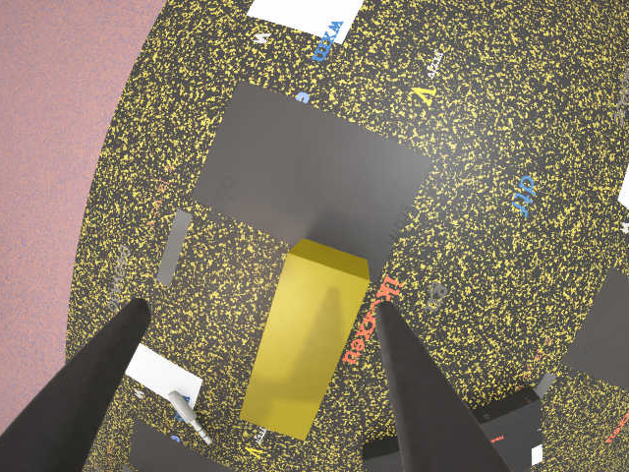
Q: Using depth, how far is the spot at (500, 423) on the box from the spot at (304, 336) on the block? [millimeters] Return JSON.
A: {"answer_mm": 181}
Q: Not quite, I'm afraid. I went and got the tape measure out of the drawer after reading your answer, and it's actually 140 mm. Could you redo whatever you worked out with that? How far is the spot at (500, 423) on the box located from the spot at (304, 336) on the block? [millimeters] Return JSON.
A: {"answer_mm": 140}
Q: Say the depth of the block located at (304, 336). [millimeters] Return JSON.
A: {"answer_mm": 144}
